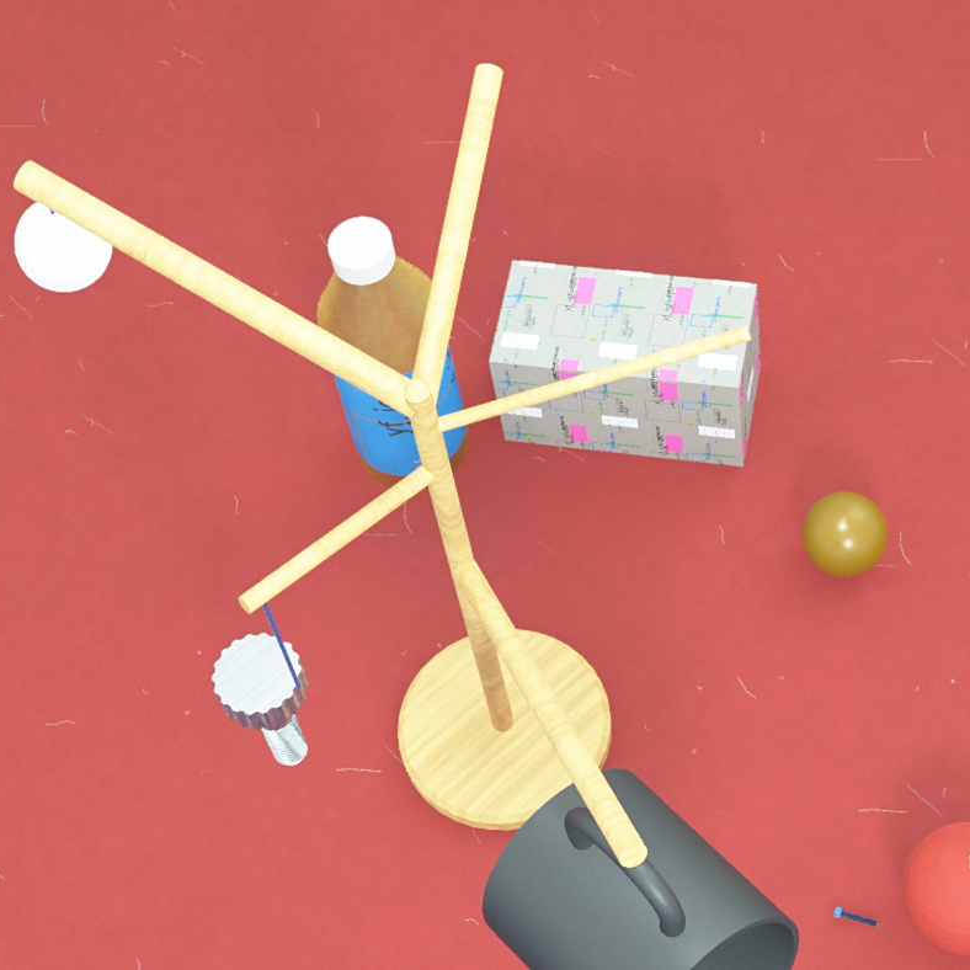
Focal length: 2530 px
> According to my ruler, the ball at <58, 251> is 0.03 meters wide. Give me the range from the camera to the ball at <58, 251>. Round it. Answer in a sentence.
The ball at <58, 251> sits 0.82 meters from the camera.
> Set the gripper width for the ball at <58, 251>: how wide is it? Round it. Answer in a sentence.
The physical width of the ball at <58, 251> comes out to 0.03 meters.
